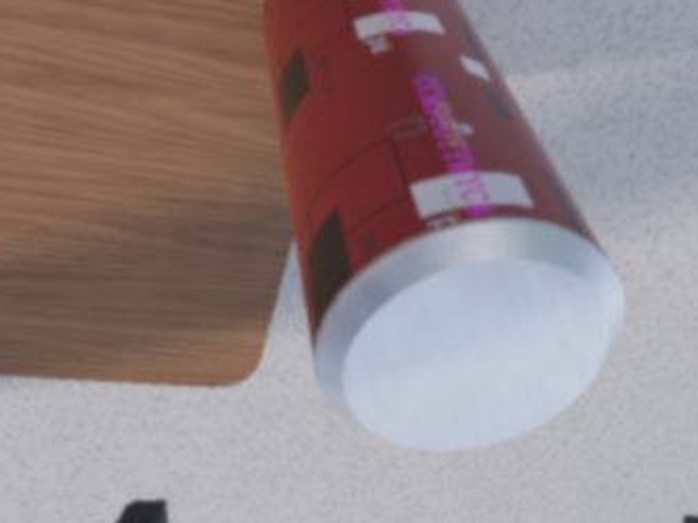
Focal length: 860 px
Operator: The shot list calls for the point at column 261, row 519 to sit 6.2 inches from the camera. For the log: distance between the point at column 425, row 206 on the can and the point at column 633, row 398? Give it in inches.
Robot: Somewhere around 11 inches.
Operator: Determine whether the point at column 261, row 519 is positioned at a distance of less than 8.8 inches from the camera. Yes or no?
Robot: no
